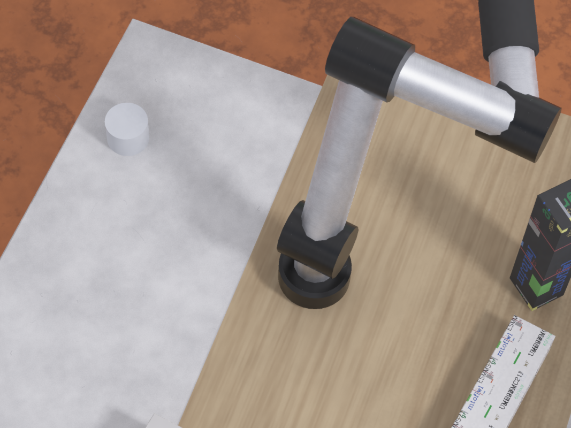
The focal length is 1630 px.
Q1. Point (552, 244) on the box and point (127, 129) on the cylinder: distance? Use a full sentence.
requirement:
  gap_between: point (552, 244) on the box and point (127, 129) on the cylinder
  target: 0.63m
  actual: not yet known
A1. The distance from point (552, 244) on the box to point (127, 129) on the cylinder is 0.49m.

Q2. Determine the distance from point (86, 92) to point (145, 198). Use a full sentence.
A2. In the real scene, point (86, 92) and point (145, 198) are separated by 1.14m, point to point.

